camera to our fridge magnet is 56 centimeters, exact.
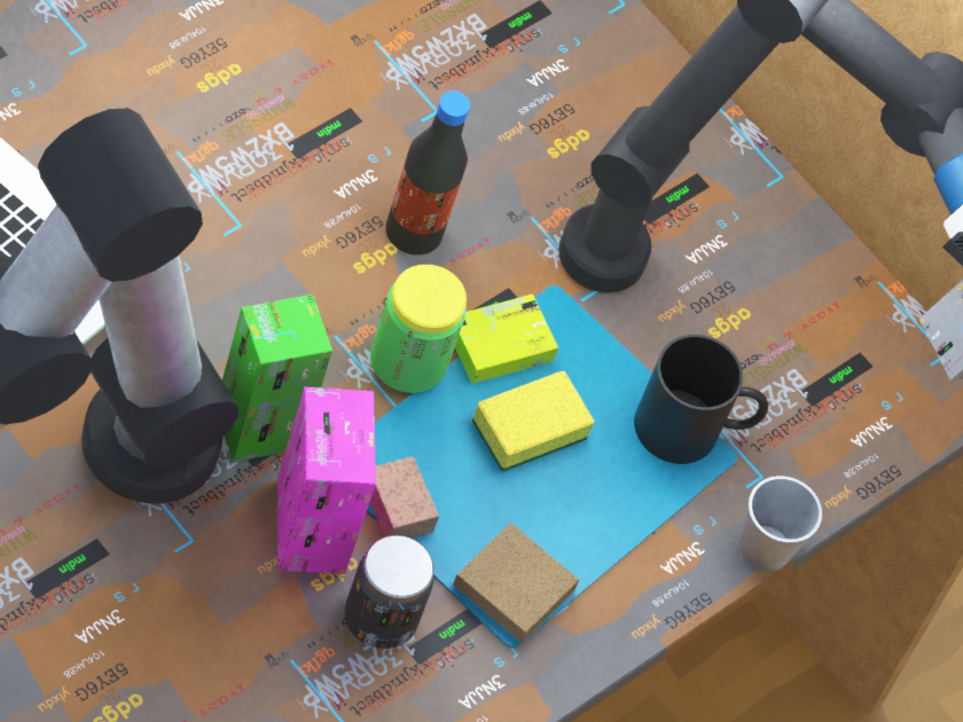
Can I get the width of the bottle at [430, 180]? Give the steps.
Distance from the camera ≈ 424.5 cm
Edges: (405, 163), (460, 181)
Size in pixels = √((460 - 405)² + (181 - 163)²) = 58 px
Focal length ≈ 4260 px
Physical size = distance from the camera × size in pixels / focal length = 424.5 × 58 / 4260 = 5.8 cm
